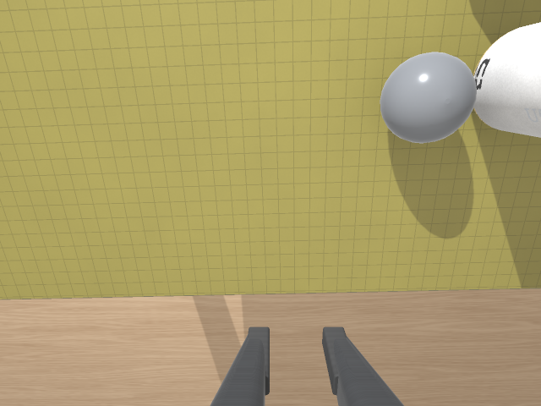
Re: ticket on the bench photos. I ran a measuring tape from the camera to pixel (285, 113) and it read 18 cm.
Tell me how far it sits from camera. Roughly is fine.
18 cm.

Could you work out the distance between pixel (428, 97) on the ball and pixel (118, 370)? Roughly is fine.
Roughly 178 cm.

